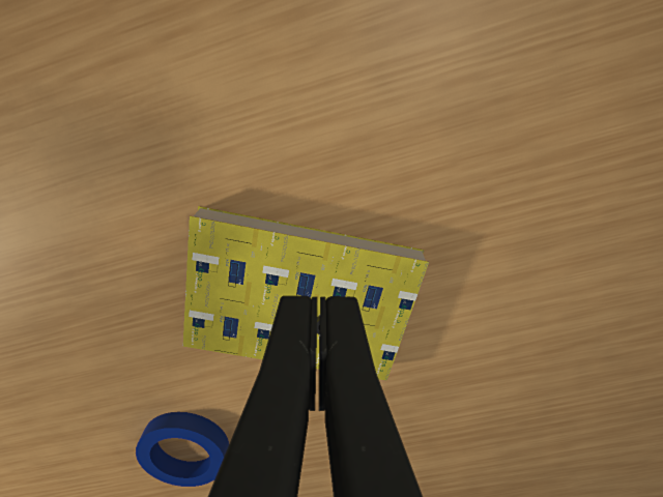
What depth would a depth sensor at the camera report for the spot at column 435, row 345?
around 45.6 centimeters

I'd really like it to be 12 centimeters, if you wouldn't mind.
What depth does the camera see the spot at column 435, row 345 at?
around 45.6 centimeters

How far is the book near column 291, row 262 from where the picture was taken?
around 38.3 centimeters

